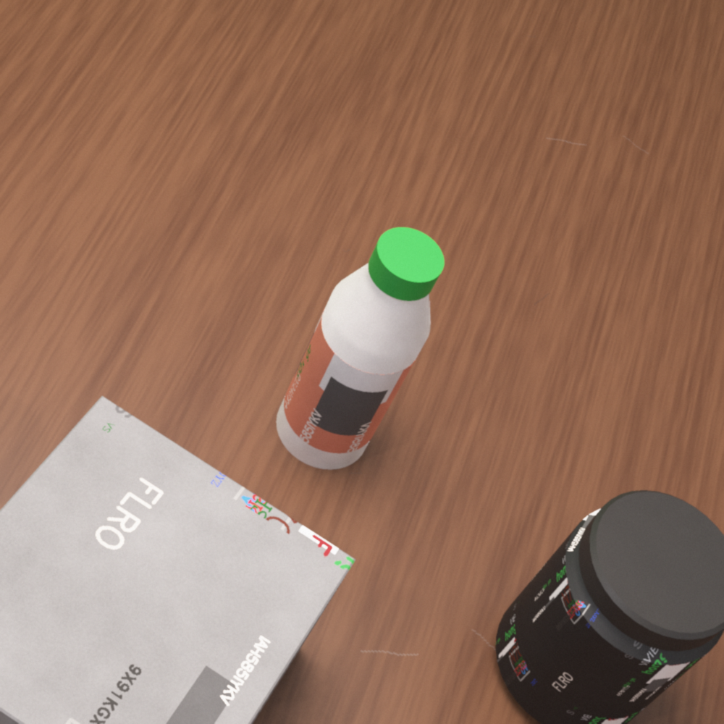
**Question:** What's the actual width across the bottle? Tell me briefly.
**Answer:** The width of the bottle is 0.046 metres.

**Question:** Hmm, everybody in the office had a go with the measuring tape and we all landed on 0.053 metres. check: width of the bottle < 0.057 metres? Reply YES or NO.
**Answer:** YES

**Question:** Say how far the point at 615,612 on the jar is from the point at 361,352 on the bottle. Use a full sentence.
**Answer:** A straight line from the point at 615,612 on the jar to the point at 361,352 on the bottle would be 0.179 metres long.

